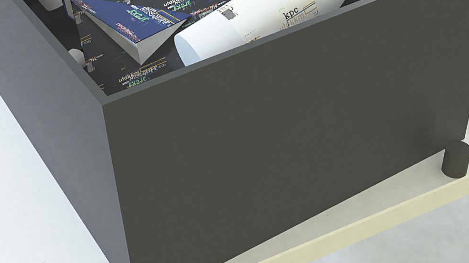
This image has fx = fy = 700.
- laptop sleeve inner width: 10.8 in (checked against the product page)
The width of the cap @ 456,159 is 0.9 in.
